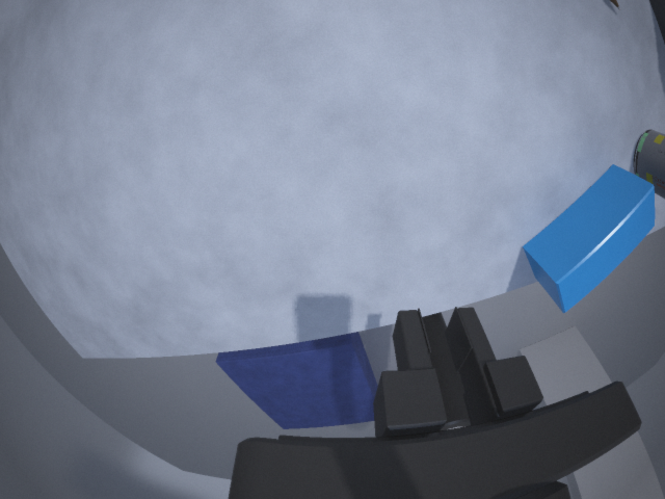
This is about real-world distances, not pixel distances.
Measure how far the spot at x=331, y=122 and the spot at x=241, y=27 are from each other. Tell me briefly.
Just about 0.074 m.
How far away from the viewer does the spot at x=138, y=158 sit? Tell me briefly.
I'd say 0.143 m.
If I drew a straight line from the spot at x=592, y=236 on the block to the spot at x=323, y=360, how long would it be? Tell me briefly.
1.01 m or so.
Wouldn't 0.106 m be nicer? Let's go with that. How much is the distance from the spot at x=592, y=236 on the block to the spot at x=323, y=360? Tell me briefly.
I get 1.01 m.
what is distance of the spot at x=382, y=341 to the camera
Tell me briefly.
It's 1.253 m away.
